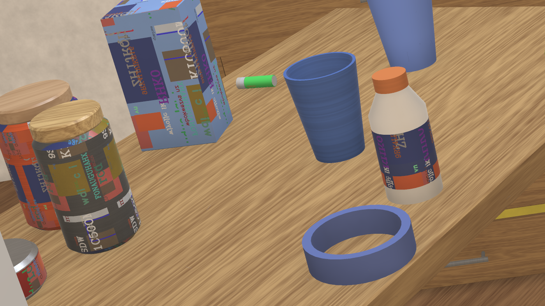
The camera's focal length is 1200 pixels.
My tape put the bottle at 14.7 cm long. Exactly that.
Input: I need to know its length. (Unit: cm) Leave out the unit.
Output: 14.7
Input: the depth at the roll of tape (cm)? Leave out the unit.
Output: 113.6
